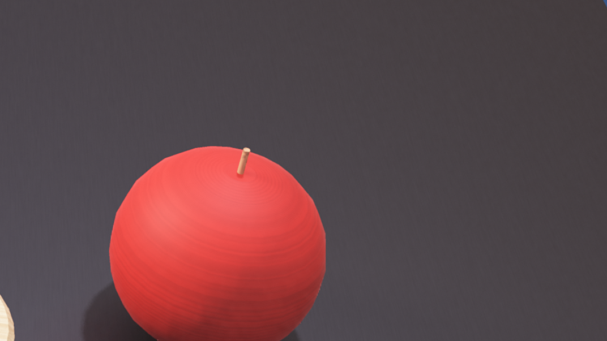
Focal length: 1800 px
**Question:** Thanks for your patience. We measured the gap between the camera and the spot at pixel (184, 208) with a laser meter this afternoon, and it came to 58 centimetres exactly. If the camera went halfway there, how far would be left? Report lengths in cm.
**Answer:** That comes to 29 centimetres.

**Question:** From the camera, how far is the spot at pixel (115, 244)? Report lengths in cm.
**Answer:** The camera is 59.7 centimetres from the spot at pixel (115, 244).

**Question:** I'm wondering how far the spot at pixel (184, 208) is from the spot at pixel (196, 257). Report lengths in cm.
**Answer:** Straight line: 1.7 centimetres.

